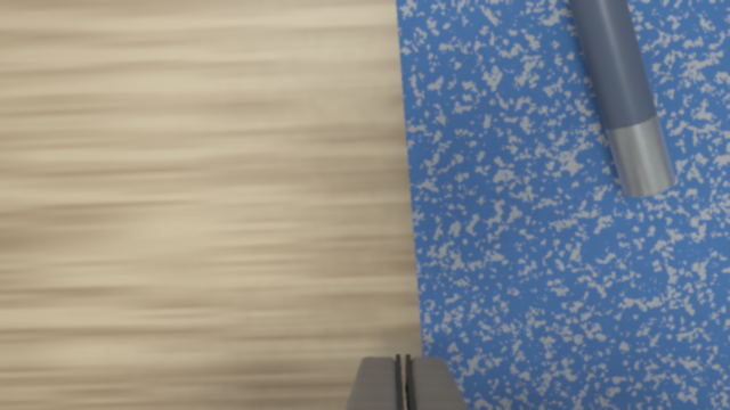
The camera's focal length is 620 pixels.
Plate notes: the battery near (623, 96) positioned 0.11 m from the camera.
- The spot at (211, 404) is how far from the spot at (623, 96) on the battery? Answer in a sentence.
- It comes to 0.11 m.
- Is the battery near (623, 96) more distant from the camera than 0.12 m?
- No
